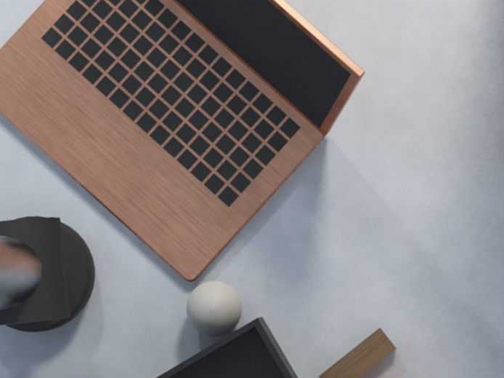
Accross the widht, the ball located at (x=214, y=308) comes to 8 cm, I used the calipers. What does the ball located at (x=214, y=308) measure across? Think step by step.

Real size: about 8.0 cm, as given
There's nothing to calculate: the width is 8.0 cm.
